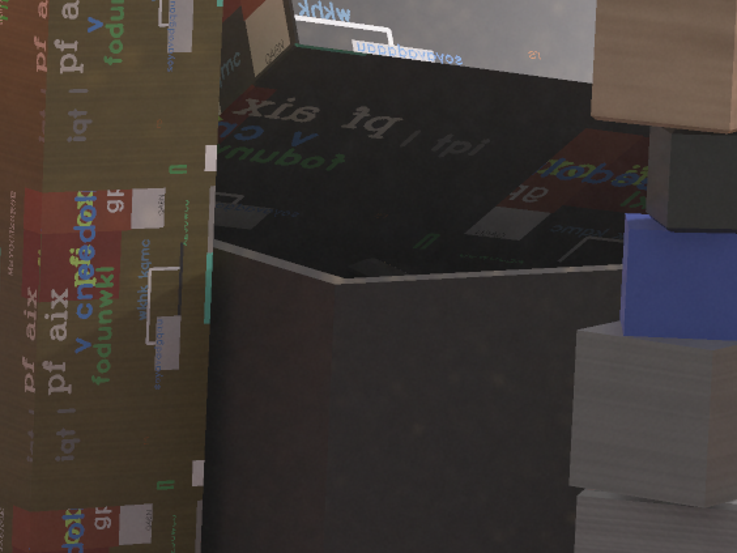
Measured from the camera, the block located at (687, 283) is 1.63 metres away.
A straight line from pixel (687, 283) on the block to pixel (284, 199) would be 0.53 metres long.
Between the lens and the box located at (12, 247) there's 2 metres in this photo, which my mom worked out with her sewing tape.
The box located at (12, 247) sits 2 metres from the camera.
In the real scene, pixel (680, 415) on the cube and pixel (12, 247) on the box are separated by 0.42 metres, point to point.
